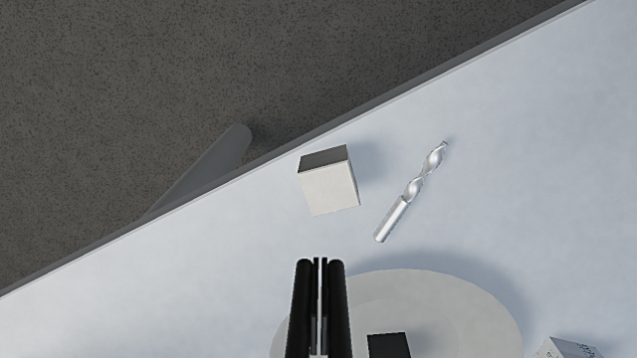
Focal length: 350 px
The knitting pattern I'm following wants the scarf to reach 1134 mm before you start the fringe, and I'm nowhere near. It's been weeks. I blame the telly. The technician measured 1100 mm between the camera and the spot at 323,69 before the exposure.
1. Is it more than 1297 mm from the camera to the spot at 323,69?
No
